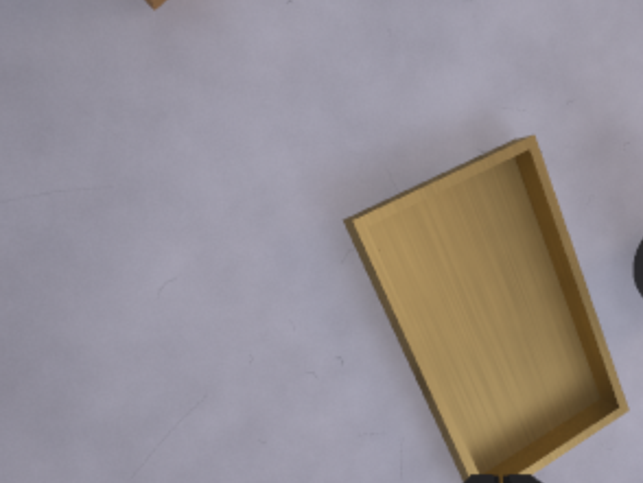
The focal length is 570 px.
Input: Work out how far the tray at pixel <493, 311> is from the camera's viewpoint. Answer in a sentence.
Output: It's roughly 243mm from the lens.
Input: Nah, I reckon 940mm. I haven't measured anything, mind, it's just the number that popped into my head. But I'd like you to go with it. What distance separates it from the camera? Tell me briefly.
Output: Approximately 243mm.
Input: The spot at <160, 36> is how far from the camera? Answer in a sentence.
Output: It's about 219mm away.
